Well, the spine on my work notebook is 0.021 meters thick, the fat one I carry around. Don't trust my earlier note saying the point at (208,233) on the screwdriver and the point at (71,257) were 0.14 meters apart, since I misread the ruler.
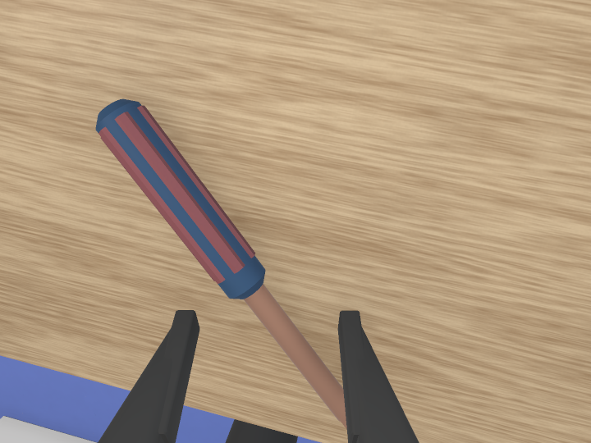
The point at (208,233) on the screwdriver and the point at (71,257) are 0.07 meters apart.
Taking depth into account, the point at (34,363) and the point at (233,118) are 0.15 meters apart.
